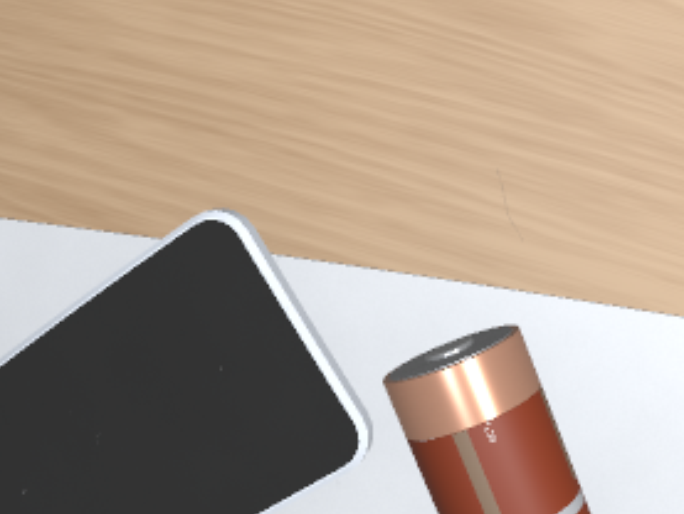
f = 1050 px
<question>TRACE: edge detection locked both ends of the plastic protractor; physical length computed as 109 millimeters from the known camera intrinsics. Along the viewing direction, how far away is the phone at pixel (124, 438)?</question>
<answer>270 millimeters</answer>
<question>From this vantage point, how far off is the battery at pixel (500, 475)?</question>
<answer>218 millimeters</answer>
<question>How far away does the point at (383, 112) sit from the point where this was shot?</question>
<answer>248 millimeters</answer>
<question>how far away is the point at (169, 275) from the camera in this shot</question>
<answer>259 millimeters</answer>
